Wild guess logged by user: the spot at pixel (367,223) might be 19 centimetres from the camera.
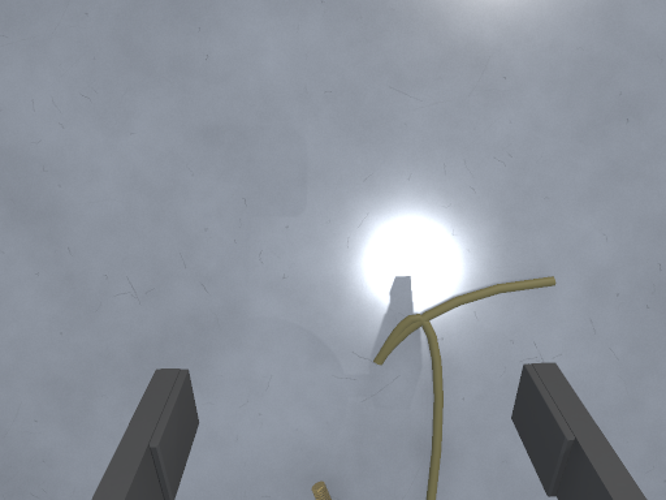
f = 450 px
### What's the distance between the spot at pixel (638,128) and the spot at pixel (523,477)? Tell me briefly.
I get 19.3 centimetres.

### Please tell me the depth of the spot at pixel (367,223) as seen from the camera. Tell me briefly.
I'd say 23.8 centimetres.

